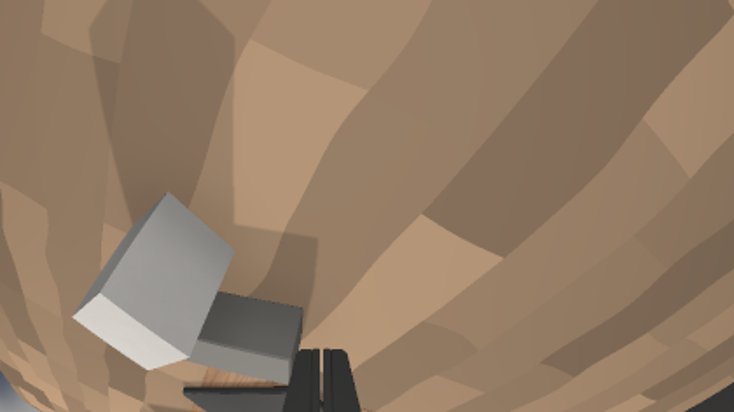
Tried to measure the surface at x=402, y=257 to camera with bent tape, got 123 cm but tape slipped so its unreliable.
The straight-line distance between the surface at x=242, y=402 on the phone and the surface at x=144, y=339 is 22.8 cm.
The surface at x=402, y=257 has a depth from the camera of 21.2 cm.
